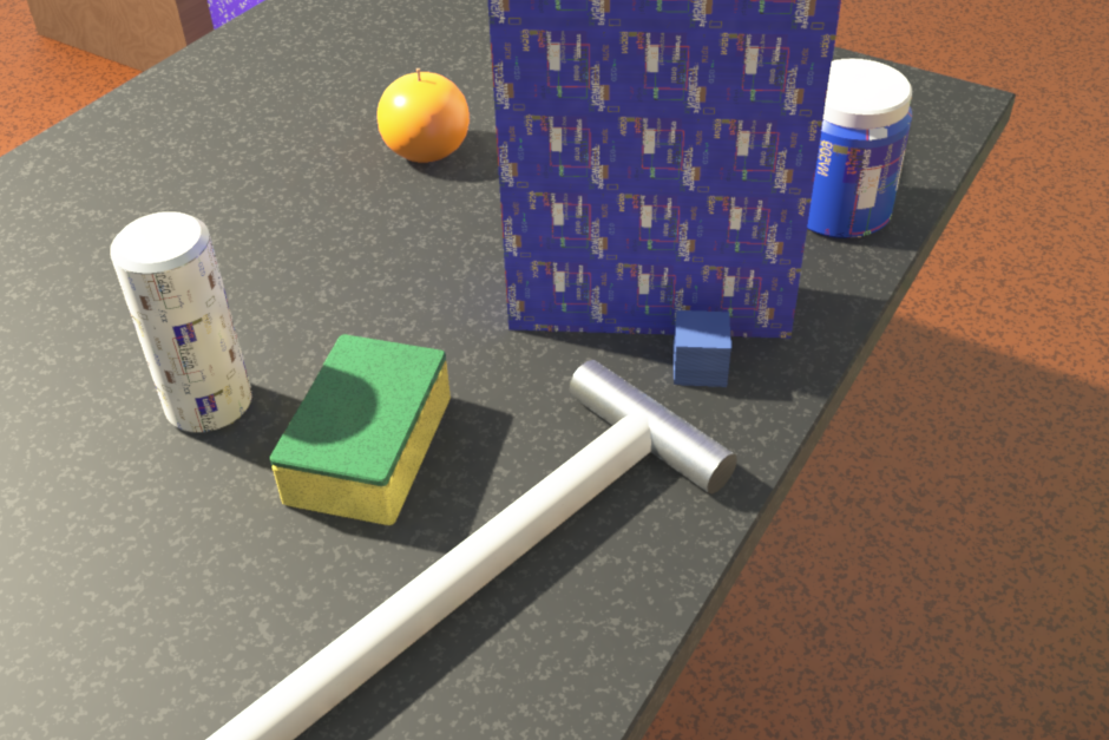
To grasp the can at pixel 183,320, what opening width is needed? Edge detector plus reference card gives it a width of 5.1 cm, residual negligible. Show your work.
Physical size ≈ 5.1 cm, as given
Answer: 5.1 cm
